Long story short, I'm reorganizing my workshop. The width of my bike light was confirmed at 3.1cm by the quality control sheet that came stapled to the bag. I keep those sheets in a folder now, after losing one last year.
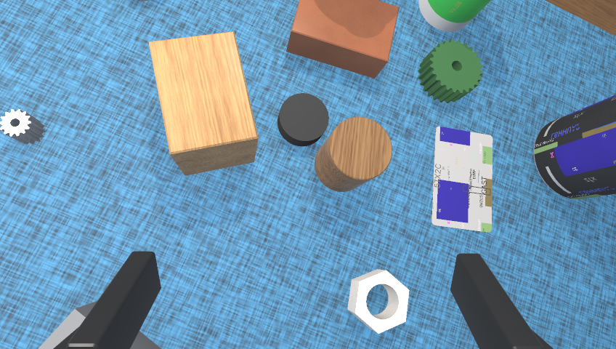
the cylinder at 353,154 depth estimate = 26.2cm
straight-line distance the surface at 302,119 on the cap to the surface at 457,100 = 14.6cm
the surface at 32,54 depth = 29.3cm
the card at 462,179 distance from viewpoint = 33.4cm
